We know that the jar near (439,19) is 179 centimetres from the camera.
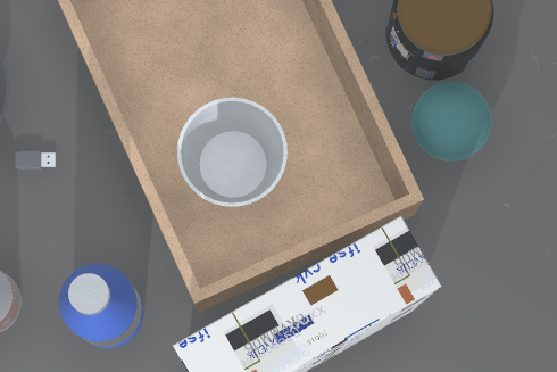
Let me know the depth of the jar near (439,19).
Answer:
That's 179 centimetres.
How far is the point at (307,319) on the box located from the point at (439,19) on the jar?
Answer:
32 centimetres
